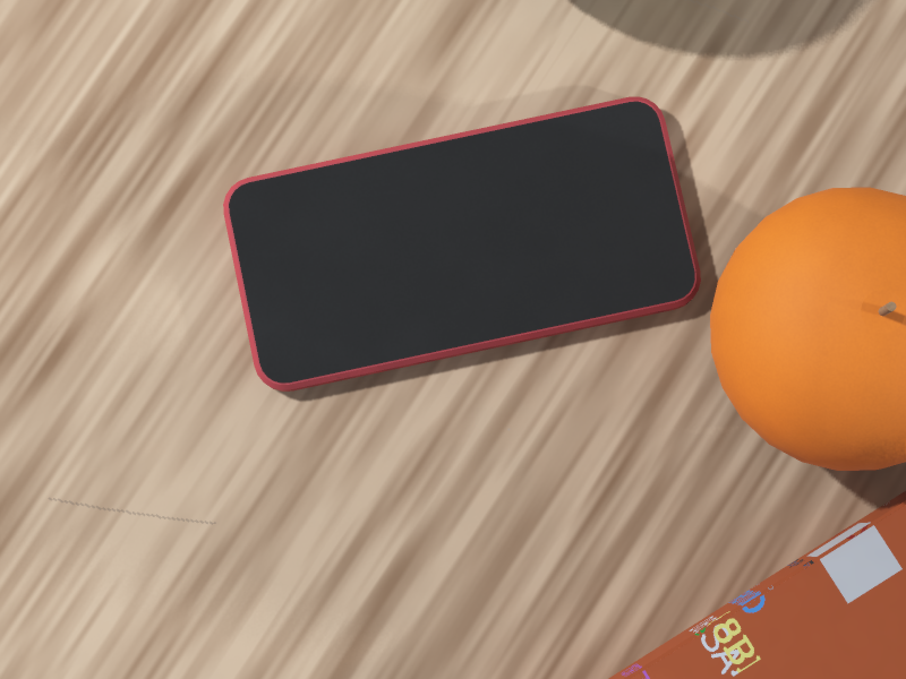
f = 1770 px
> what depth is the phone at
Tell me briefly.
Somewhere near 0.555 meters.
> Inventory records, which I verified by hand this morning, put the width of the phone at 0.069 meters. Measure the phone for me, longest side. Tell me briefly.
0.142 meters end to end.
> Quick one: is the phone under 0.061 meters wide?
no
